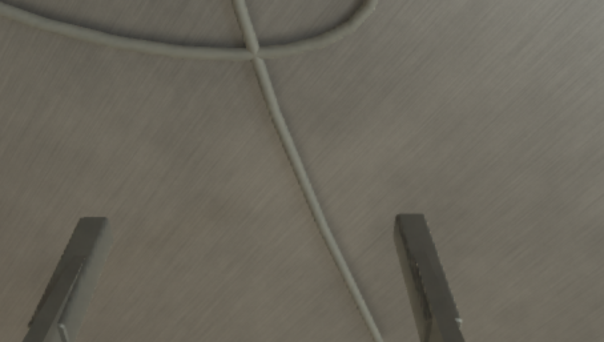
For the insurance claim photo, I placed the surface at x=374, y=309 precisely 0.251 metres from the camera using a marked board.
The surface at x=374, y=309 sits 0.251 metres from the camera.
